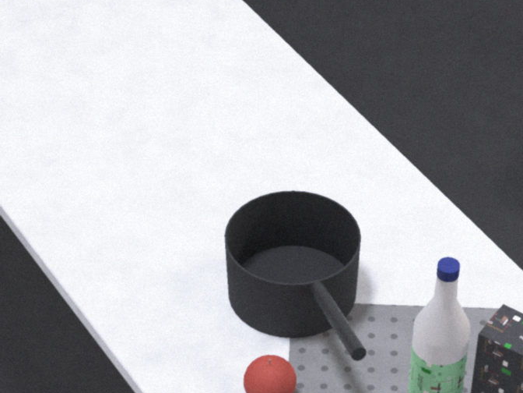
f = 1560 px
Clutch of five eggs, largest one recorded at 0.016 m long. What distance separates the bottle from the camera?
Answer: Roughly 2.07 m
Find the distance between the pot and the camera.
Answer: Roughly 2.42 m
